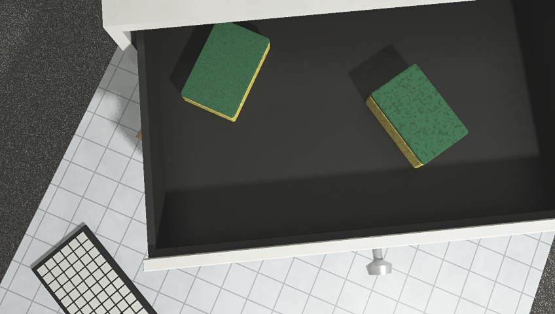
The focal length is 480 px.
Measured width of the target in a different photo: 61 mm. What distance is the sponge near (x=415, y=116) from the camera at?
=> 528 mm
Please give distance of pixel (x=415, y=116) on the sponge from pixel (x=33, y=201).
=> 1474 mm
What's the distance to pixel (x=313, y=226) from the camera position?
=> 545 mm
